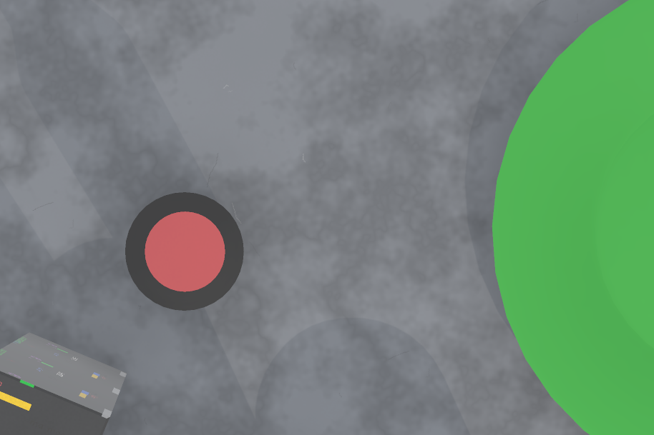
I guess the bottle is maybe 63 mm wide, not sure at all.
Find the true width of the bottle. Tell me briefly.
I'd say 46 mm.
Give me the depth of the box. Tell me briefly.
Approximately 528 mm.
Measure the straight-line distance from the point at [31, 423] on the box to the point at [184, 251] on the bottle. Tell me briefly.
Approximately 110 mm.
